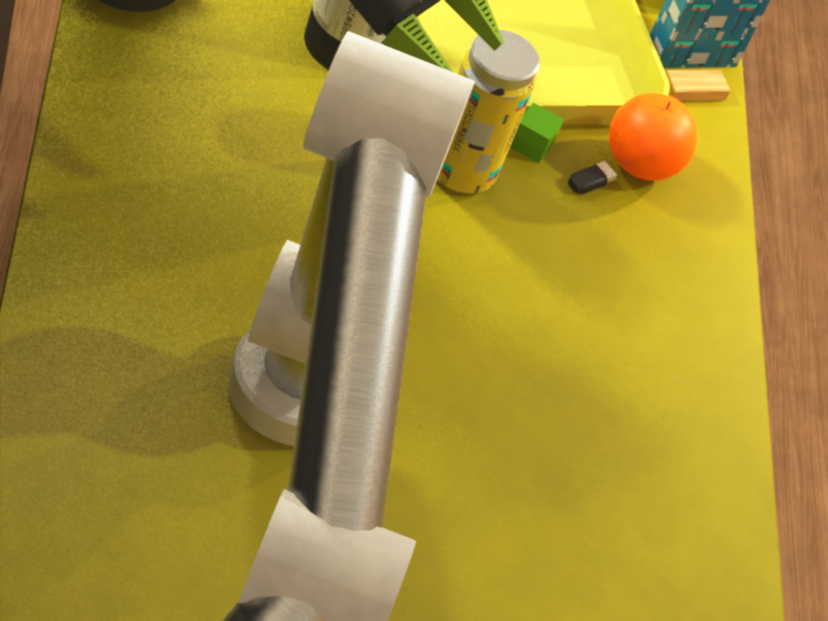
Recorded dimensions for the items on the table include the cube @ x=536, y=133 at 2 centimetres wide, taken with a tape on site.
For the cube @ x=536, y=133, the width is 2 centimetres.
